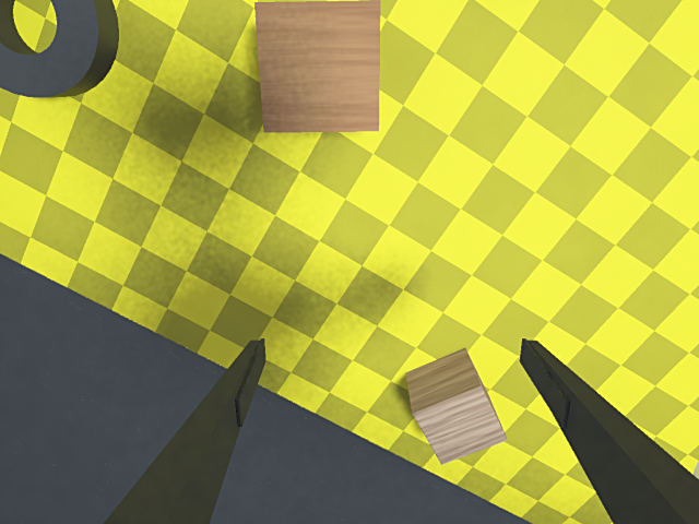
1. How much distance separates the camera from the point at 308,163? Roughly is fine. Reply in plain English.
It's 24 centimetres away.
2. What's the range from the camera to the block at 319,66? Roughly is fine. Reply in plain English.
Roughly 18 centimetres from the viewpoint.
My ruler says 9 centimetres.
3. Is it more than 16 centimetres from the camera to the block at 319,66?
No
